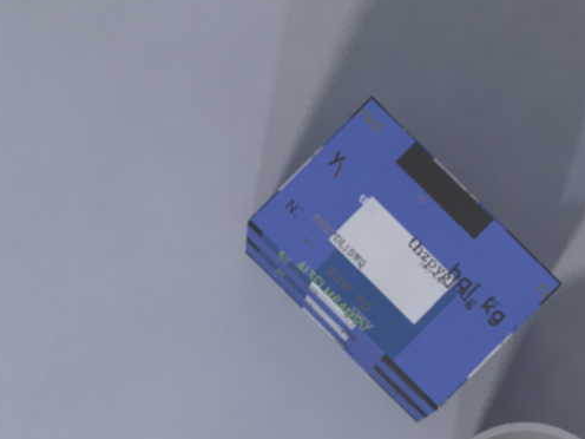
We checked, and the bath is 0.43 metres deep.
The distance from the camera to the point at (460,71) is 1.84 metres.
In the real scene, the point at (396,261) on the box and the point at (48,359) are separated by 0.23 metres, point to point.
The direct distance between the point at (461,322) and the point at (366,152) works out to 0.07 metres.
